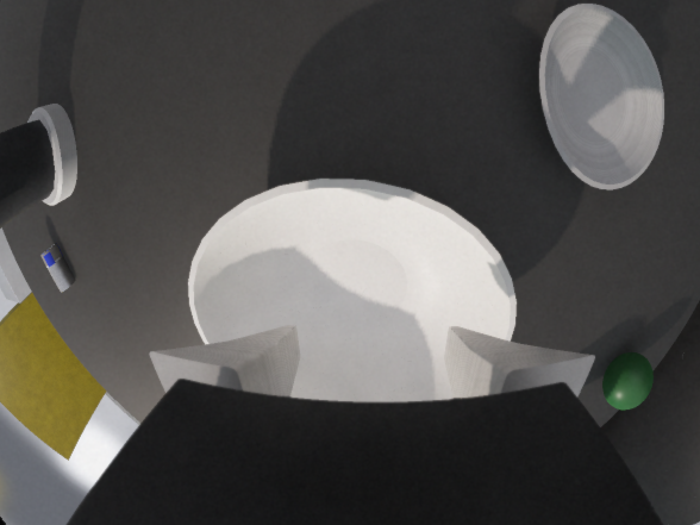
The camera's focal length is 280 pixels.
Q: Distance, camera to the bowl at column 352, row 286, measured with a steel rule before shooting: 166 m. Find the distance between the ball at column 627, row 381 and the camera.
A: approx. 158 mm
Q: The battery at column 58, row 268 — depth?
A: approx. 184 mm
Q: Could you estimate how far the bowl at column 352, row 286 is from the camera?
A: I think there's been a mix-up: it looks like 166 mm, not 166 m.
